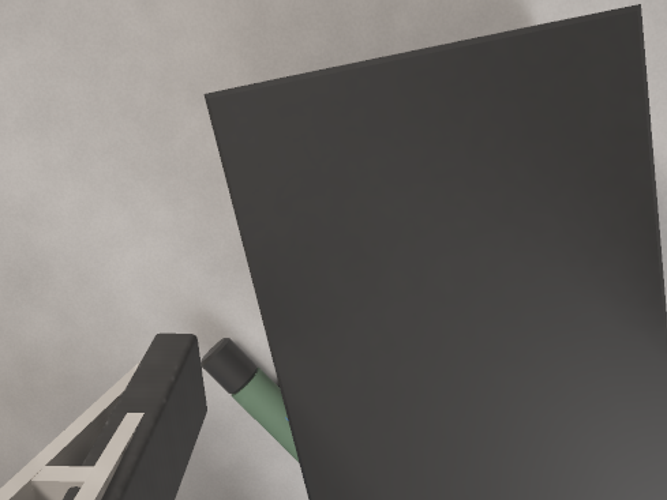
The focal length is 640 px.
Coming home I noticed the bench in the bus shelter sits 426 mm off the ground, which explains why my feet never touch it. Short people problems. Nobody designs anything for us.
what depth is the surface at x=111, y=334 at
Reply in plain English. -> It's 200 mm away.
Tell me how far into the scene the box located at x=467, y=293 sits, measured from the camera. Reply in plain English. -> About 101 mm from the camera.
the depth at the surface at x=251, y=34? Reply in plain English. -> Approximately 168 mm.
